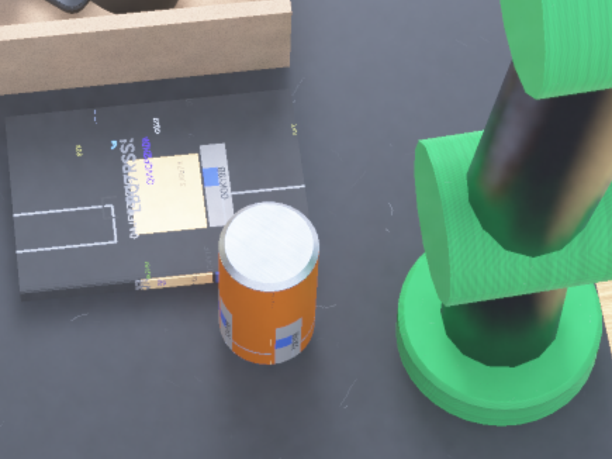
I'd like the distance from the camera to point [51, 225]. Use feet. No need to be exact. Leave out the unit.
6

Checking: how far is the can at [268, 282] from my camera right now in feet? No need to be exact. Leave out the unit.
6

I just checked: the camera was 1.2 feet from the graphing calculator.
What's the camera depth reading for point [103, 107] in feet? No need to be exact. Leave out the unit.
7

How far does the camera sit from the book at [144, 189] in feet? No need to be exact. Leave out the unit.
6

